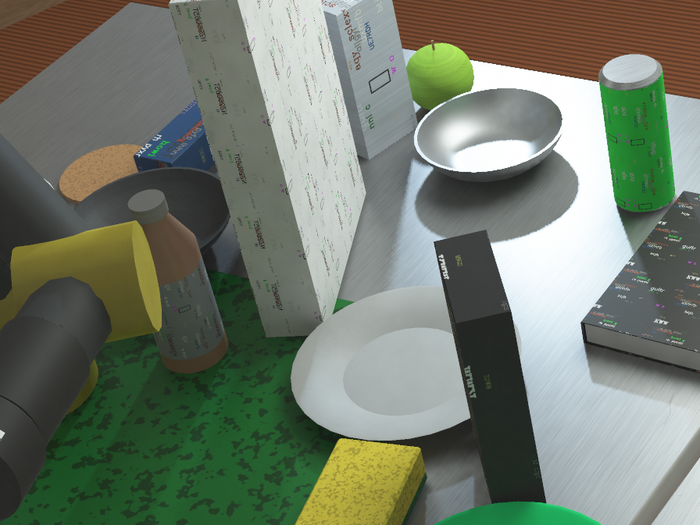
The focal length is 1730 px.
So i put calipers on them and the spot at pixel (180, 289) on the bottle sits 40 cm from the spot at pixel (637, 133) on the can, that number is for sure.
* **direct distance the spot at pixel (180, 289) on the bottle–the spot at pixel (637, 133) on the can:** 40 cm.
